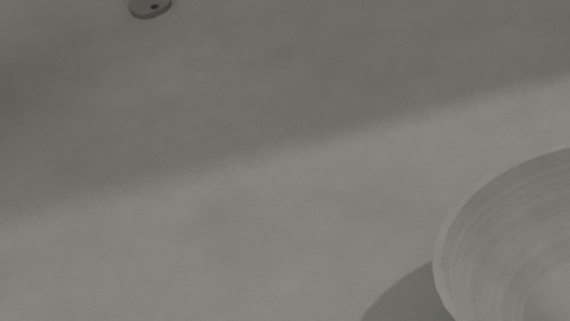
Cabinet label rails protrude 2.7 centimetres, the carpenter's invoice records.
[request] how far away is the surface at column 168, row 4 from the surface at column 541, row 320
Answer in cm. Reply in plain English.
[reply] Around 27.6 centimetres.
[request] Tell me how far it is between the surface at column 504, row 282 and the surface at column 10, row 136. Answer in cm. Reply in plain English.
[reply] Around 24.3 centimetres, point to point.
